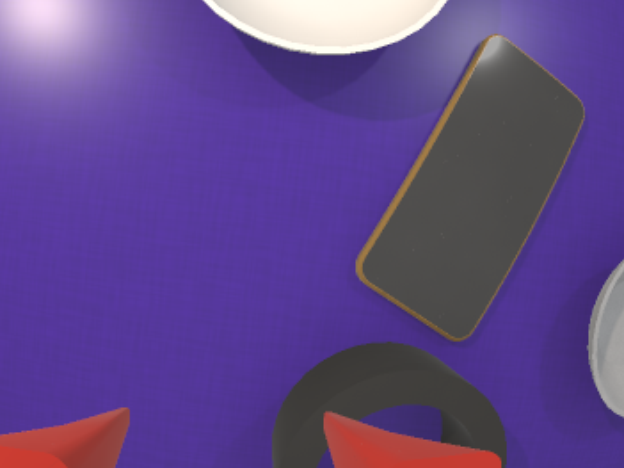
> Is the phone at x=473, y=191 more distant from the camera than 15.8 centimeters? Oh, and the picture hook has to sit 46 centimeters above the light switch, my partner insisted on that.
Yep.
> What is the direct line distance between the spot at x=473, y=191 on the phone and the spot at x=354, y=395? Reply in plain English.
Looks like 11.5 centimeters.
